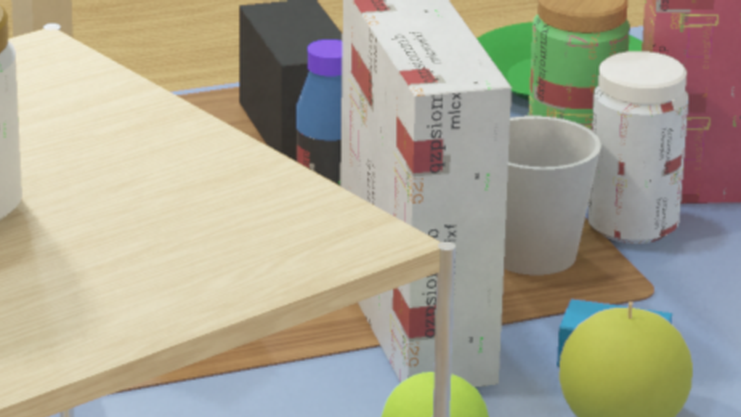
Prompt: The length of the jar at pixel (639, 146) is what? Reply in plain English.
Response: Estimated 13 cm.

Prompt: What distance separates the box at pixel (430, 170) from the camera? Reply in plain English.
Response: Approximately 180 cm.

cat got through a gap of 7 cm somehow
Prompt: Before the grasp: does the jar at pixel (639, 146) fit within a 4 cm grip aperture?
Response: no

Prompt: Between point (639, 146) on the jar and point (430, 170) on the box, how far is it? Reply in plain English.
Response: Looks like 26 cm.

